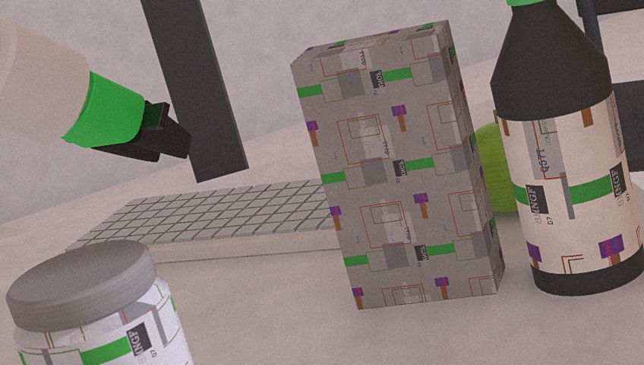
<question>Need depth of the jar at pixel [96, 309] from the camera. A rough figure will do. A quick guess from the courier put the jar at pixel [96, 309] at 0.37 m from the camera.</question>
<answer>0.49 m.</answer>
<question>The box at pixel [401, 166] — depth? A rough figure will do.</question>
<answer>0.71 m.</answer>
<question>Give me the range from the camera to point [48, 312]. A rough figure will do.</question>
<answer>0.49 m.</answer>
